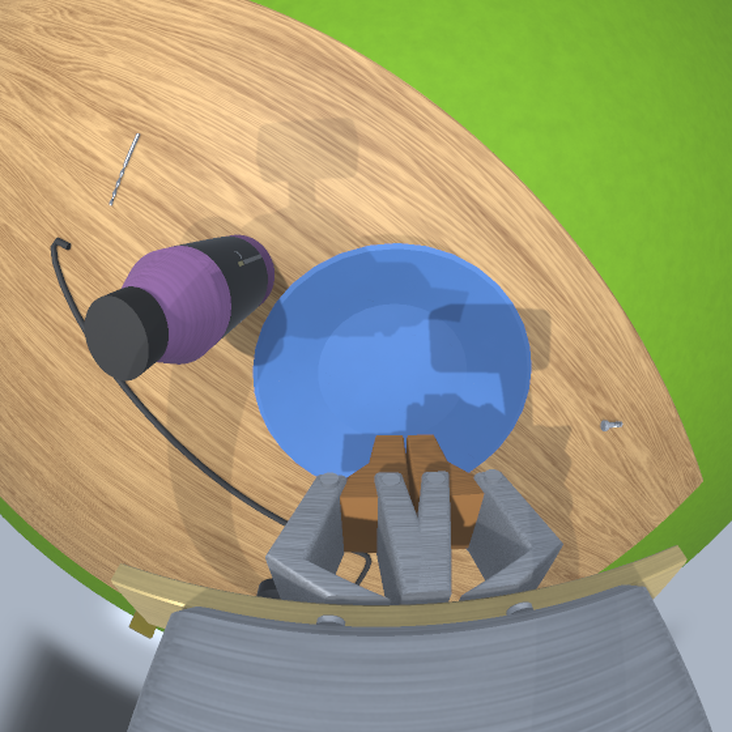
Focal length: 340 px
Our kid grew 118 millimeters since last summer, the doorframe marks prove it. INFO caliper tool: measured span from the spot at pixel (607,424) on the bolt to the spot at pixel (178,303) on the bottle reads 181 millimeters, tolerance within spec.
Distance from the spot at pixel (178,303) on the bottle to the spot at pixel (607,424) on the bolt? 181 millimeters
